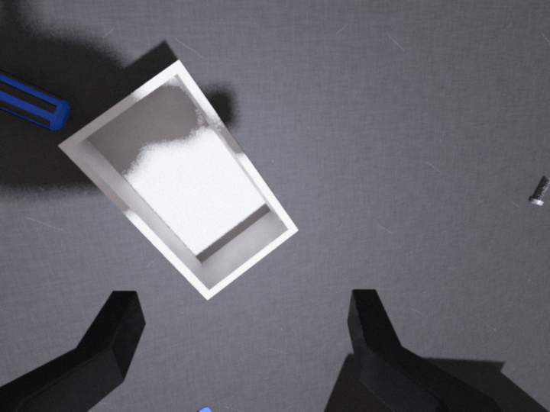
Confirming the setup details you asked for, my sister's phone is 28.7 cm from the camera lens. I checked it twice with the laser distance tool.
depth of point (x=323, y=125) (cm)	28.3
